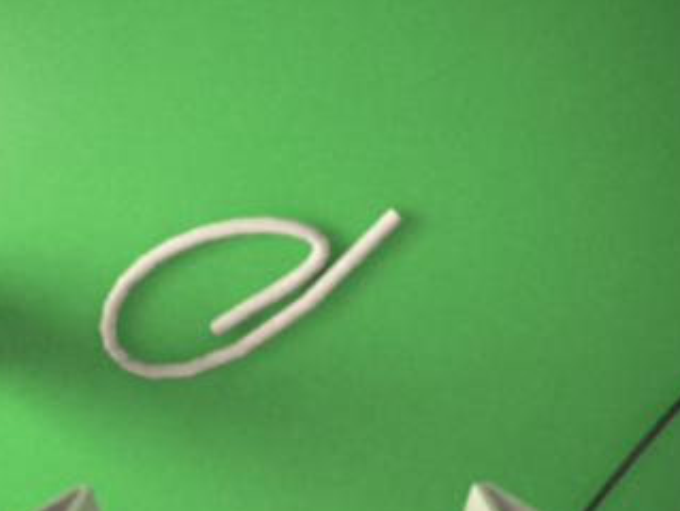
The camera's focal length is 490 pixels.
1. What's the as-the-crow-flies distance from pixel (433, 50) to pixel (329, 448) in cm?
Roughly 17.9 cm in a straight line.
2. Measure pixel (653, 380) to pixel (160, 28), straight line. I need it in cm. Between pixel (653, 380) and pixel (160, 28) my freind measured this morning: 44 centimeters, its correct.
Straight line: 44 cm.
